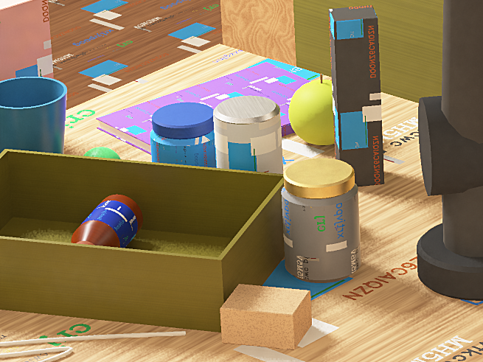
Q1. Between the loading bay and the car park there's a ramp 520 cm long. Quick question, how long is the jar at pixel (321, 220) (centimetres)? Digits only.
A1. 12

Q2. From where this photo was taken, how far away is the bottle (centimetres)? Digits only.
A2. 343

